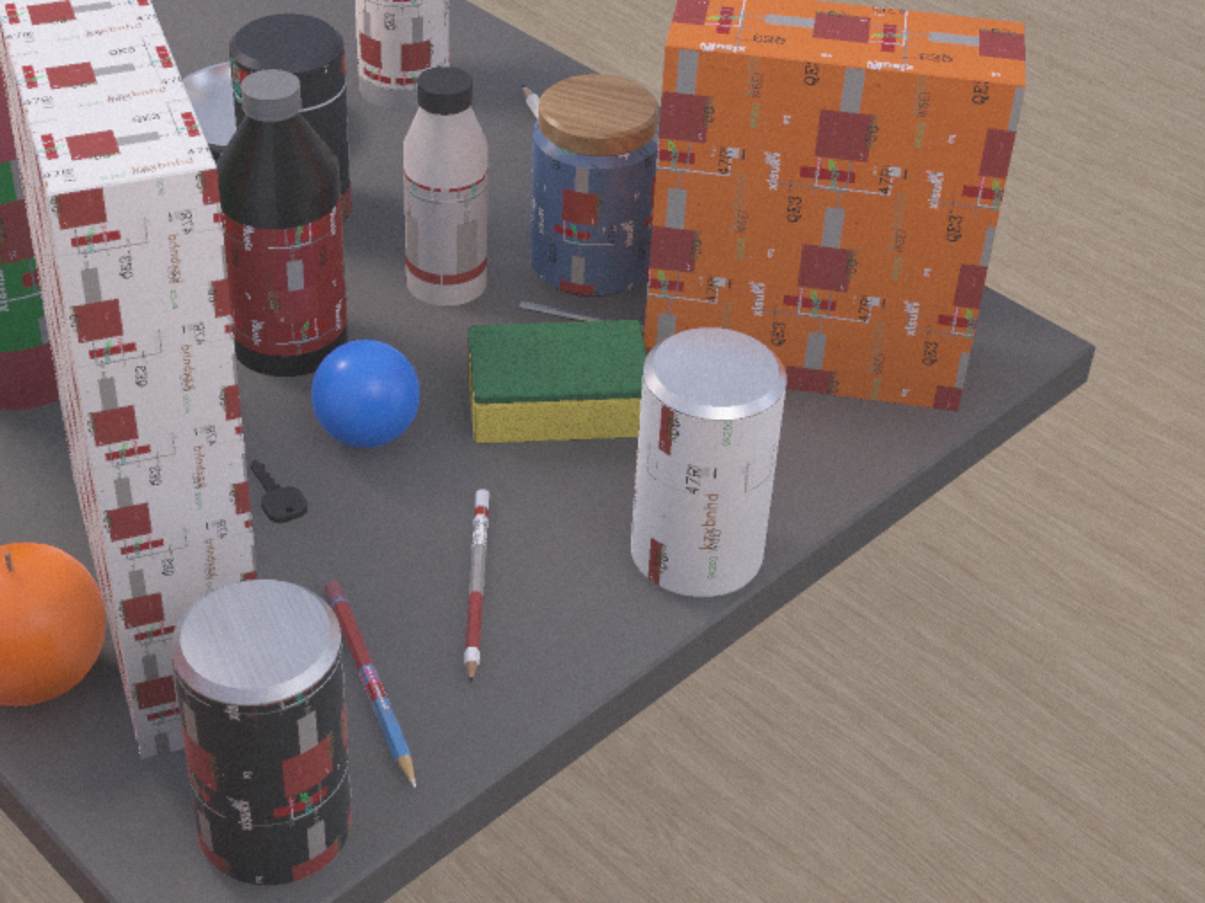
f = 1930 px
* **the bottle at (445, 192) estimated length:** 14.1 centimetres
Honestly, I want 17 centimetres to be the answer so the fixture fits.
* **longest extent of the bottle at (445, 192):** 14.1 centimetres
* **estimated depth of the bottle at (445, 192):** 107.1 centimetres
